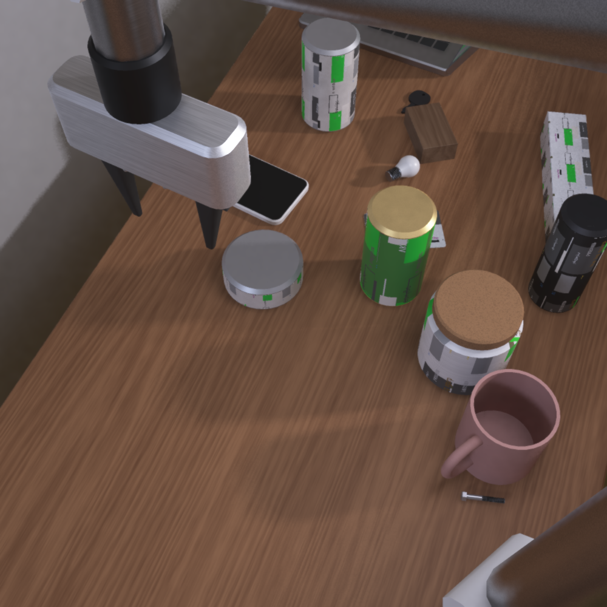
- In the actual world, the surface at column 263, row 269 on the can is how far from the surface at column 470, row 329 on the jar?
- 22.9 cm
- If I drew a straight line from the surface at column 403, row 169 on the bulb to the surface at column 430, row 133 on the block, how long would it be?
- 6.3 cm
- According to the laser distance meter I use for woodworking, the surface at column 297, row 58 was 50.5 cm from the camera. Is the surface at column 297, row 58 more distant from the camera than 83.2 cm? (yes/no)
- no
